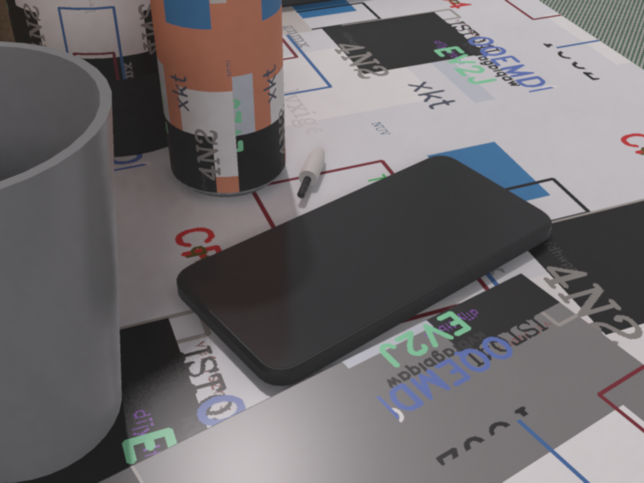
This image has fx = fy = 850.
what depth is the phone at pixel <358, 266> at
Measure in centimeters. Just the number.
32.7
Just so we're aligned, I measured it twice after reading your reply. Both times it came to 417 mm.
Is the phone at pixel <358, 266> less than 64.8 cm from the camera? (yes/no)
Yes.
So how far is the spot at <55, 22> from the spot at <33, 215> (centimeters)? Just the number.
24.9
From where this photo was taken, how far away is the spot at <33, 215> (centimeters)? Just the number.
25.2
